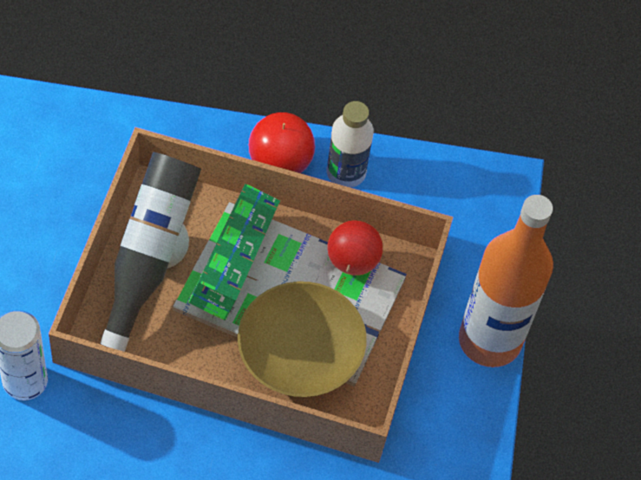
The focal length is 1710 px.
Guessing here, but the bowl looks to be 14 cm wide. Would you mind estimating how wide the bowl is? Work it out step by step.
Depth ≈ 199.6 cm
Edges: (238, 339), (366, 339)
Apparent span = 366 - 238 = 128 px
Actual span = depth · apparent span / focal length = 199.6 · 128 / 1710 = 14.9 cm
